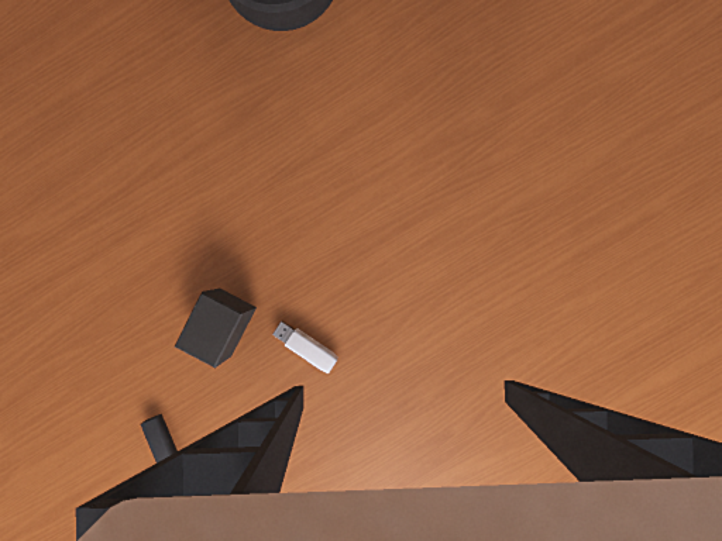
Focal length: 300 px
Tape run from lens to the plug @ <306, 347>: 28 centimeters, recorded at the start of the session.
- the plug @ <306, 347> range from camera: 28 centimeters.
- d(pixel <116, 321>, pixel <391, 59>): 36.3 centimeters.
